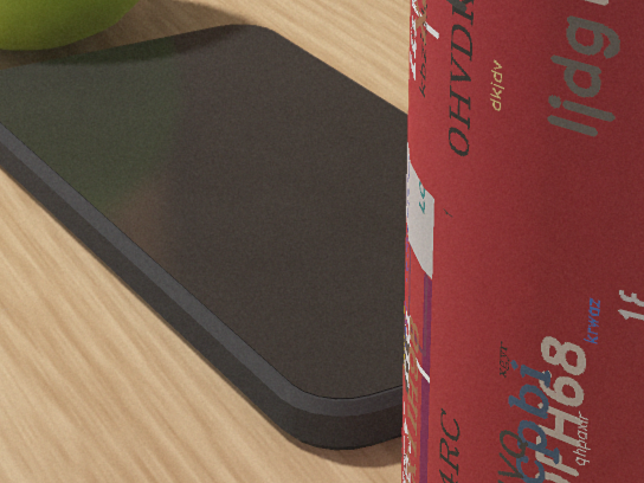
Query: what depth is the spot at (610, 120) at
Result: 7.4 inches
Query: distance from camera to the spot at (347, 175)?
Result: 13.8 inches
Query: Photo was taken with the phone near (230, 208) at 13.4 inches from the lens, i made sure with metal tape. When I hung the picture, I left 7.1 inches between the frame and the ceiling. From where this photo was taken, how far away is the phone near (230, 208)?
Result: 13.4 inches
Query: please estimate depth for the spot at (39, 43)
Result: 16.4 inches
